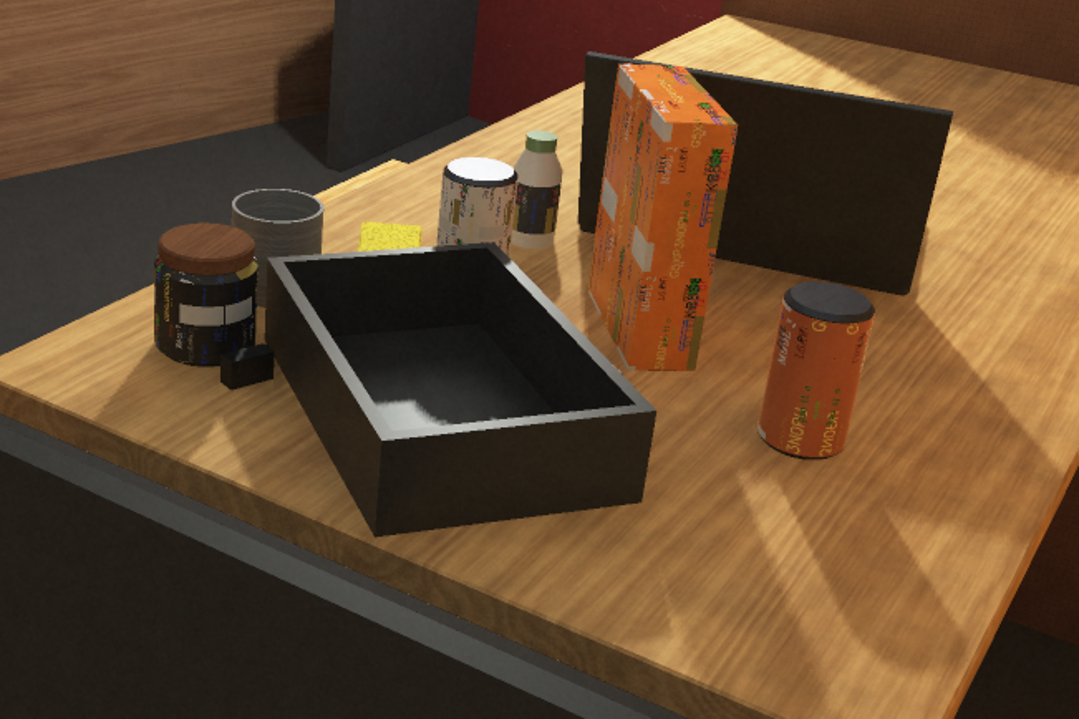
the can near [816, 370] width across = 65 mm
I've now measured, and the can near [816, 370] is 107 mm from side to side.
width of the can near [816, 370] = 107 mm
